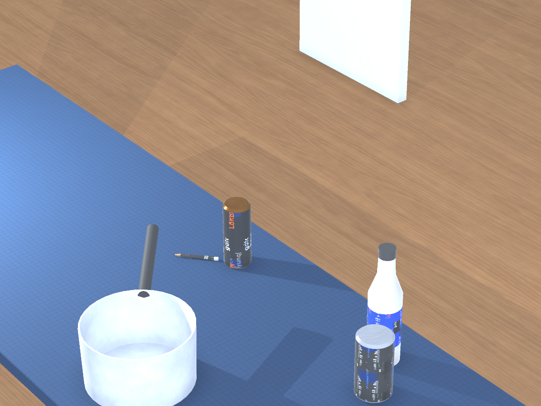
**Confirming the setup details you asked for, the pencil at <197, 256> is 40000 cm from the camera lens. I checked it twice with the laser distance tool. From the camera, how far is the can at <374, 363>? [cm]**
255 cm

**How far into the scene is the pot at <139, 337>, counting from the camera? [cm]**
273 cm

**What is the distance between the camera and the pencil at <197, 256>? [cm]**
I think there's been a mix-up: it looks like 297 cm, not 40000 cm.

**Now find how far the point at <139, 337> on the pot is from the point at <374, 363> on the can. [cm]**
44 cm

